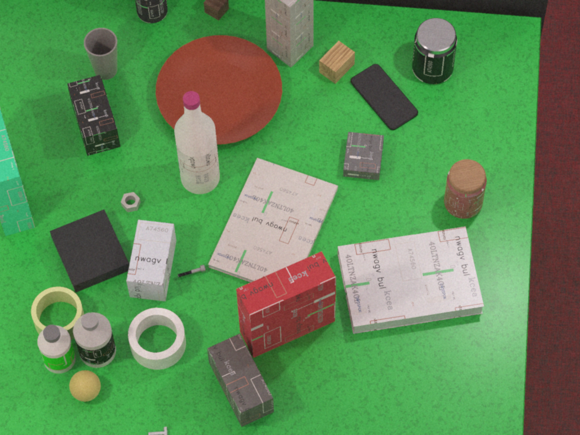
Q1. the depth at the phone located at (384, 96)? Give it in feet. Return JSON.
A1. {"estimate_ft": 12.1}

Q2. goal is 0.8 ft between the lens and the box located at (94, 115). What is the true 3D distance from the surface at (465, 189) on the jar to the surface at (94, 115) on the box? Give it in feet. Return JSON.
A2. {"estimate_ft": 2.4}

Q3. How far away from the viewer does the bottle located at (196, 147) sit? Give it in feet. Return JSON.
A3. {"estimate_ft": 11.3}

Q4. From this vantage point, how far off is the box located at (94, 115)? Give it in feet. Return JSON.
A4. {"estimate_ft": 11.8}

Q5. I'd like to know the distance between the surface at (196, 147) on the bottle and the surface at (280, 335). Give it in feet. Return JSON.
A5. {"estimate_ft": 1.2}

